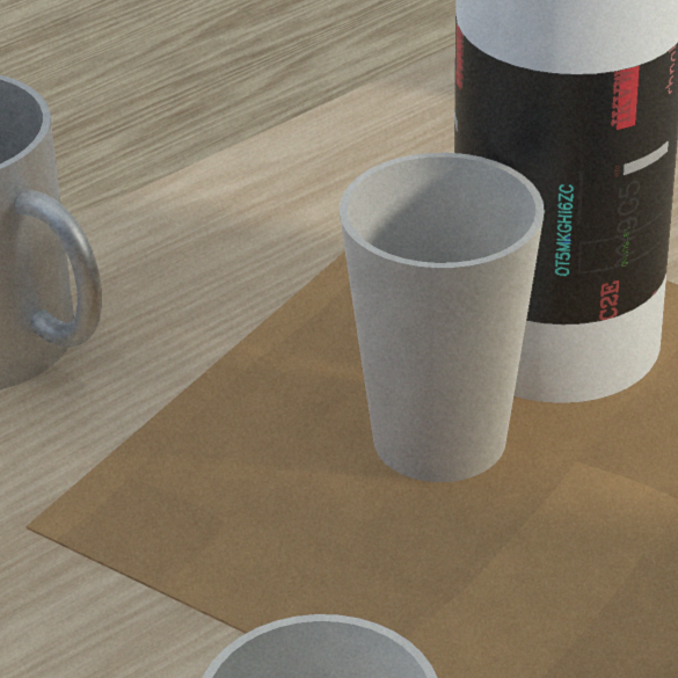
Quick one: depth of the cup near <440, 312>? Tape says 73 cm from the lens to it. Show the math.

Distance ≈ 73.0 cm (given)
So the depth is 73.0 cm.
